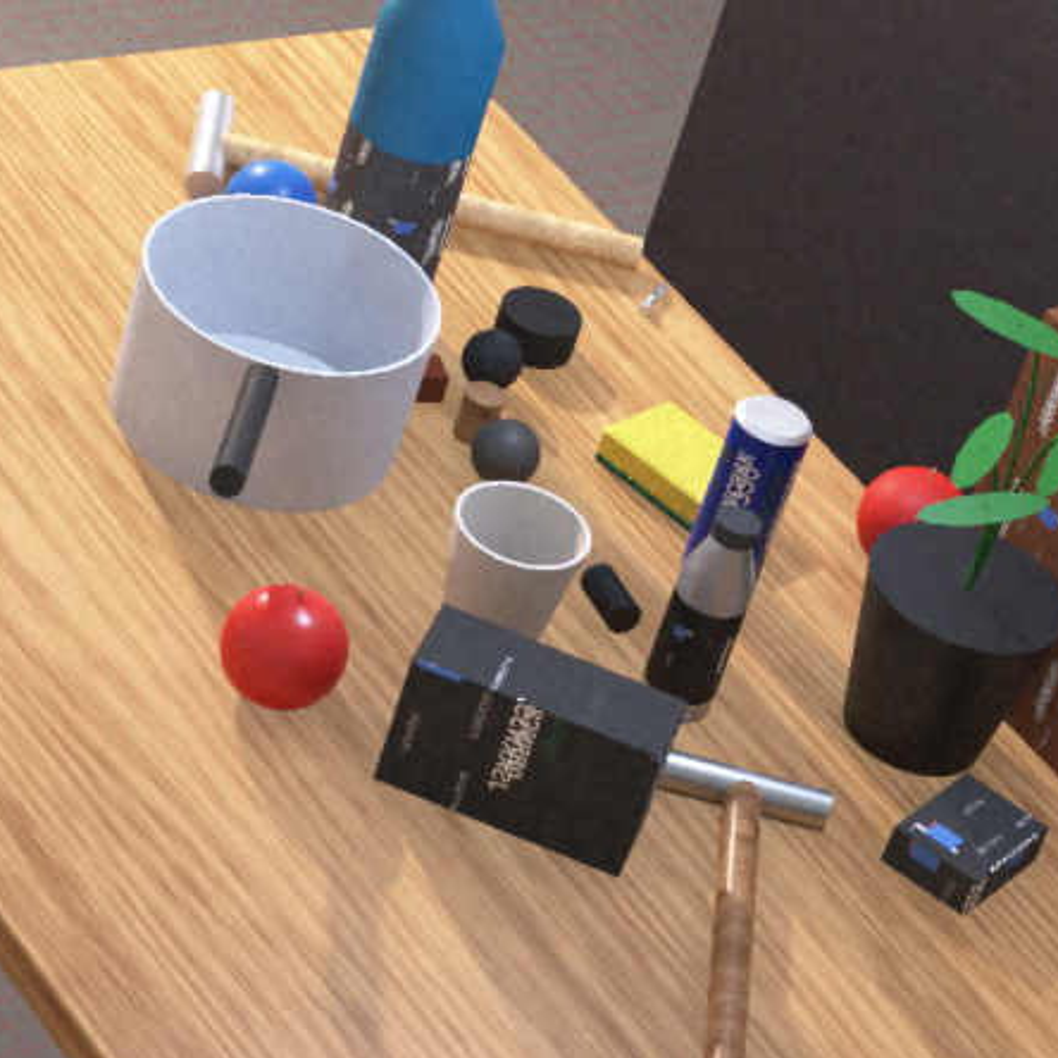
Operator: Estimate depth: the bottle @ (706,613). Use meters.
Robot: 3.04 m
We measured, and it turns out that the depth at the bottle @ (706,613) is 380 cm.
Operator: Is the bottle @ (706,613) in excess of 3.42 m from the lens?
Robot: yes
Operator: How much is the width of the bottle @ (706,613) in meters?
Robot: 0.06 m
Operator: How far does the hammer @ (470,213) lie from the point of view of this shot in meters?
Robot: 4.33 m
